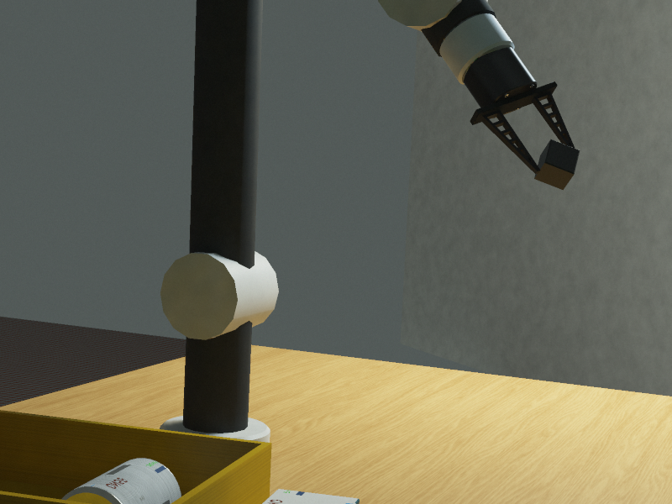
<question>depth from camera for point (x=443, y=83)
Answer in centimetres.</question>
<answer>594 cm.</answer>
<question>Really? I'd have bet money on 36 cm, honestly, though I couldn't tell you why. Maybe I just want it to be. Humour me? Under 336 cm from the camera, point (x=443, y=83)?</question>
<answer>no</answer>
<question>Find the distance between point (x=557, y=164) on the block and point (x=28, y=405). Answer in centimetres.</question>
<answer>~82 cm</answer>
